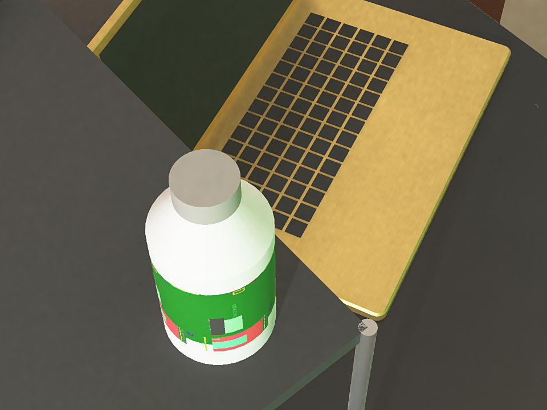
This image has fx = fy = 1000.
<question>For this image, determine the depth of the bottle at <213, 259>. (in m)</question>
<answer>~0.425 m</answer>
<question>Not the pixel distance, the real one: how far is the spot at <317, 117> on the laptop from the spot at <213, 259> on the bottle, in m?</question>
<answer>~0.576 m</answer>
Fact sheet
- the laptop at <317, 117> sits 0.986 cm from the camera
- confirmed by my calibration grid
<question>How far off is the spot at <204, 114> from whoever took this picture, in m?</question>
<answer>~0.955 m</answer>
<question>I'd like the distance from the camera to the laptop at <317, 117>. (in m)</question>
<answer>0.986 cm can't be right. It looks like about 0.986 m.</answer>
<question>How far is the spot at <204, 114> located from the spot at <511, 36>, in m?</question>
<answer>~0.347 m</answer>
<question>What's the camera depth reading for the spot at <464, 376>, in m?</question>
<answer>~0.842 m</answer>
